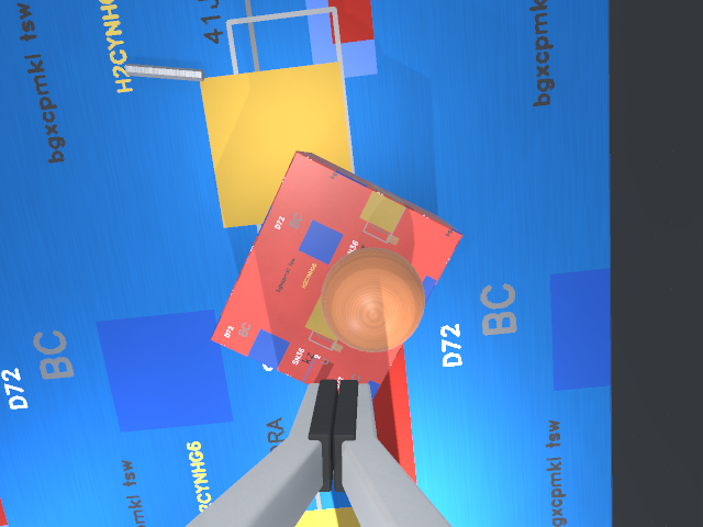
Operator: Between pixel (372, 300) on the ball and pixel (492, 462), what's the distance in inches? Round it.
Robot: 10 inches
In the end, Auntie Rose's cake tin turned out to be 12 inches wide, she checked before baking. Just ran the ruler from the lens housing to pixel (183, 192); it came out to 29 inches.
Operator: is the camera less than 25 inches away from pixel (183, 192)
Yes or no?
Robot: no
